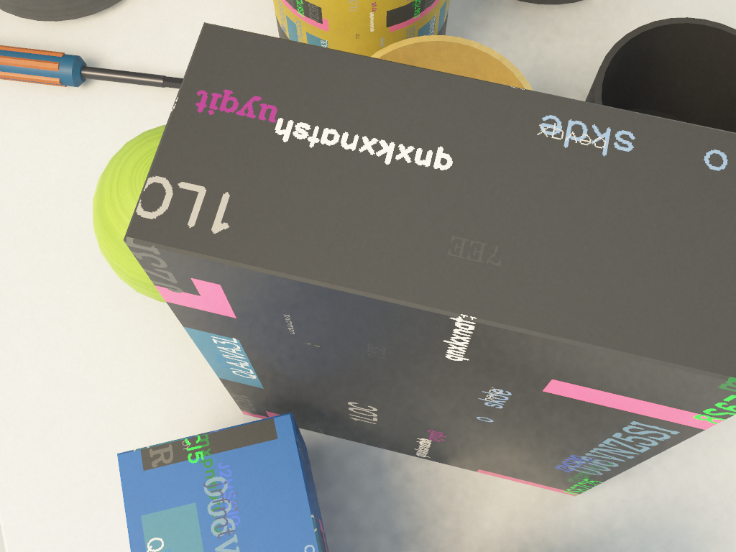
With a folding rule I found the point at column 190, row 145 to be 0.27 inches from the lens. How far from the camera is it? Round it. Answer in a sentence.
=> About 9 inches, going by the photo. Is 0.27 inches a typo?
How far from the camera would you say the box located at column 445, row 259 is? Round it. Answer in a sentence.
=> It's 8 inches away.
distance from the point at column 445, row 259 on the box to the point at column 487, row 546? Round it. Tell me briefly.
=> Close to 9 inches.
